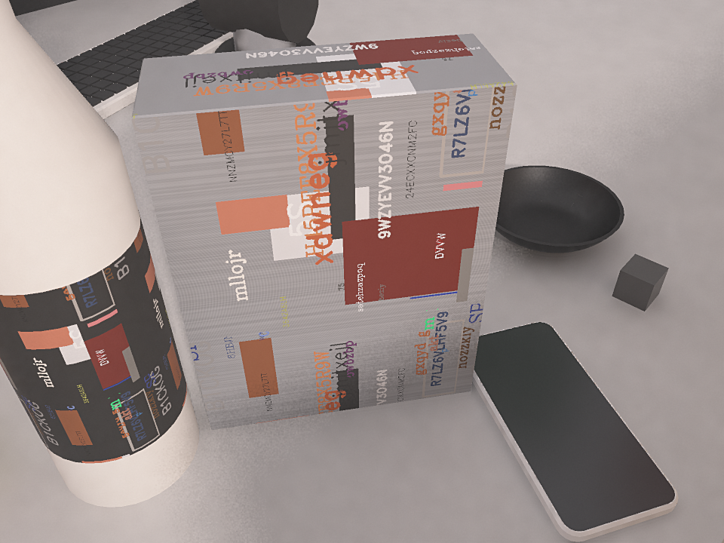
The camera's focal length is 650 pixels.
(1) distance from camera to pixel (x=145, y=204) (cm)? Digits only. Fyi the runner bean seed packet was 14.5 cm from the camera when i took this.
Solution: 55.9
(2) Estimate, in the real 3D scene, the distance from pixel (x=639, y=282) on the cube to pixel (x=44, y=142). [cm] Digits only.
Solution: 37.3
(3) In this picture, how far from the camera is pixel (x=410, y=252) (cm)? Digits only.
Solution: 32
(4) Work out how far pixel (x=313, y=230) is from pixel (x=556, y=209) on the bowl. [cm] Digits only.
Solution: 30.3
